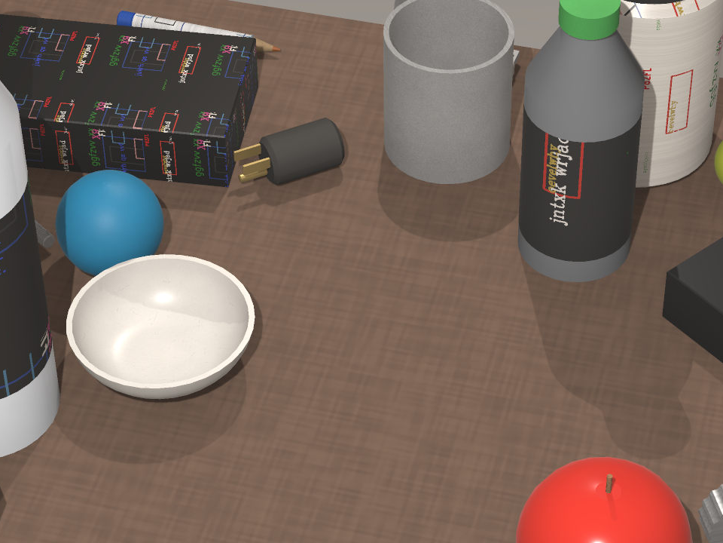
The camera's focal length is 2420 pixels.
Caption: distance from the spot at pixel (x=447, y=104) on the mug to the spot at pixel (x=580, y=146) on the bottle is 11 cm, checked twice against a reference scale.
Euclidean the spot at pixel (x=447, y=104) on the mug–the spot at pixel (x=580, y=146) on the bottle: 11 cm
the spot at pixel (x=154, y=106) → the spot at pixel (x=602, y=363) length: 29.5 cm
